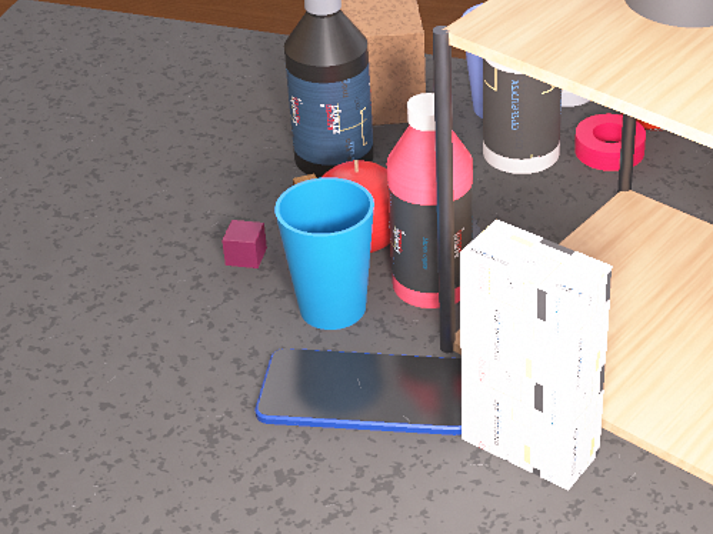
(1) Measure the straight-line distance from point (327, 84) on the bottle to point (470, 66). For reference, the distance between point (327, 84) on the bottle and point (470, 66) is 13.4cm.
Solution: 13.4cm
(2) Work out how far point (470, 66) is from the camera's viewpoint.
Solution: approx. 110.9cm
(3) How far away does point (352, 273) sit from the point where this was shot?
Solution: approx. 92.2cm
